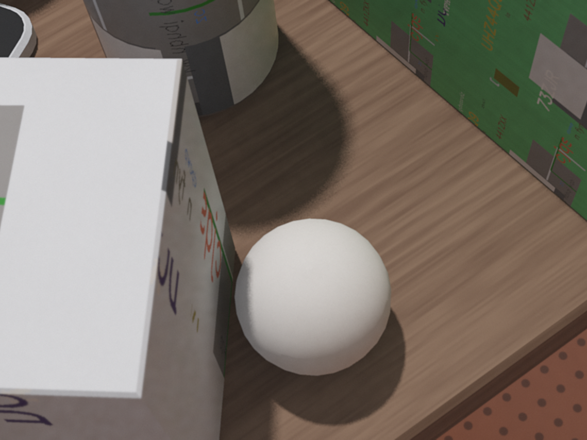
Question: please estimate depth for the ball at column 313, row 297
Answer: 23.7 cm

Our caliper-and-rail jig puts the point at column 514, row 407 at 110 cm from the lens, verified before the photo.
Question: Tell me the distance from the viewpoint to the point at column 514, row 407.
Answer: 110 cm

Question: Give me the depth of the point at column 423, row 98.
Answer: 33.3 cm

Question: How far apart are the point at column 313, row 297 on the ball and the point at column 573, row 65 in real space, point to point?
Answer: 9.1 cm

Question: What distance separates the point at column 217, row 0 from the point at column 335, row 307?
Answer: 9.3 cm

